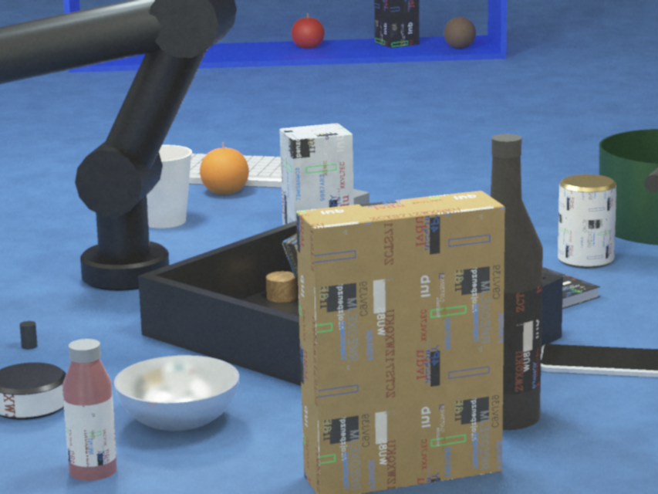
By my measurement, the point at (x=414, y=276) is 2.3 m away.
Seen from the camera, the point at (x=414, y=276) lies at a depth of 2.3 m.
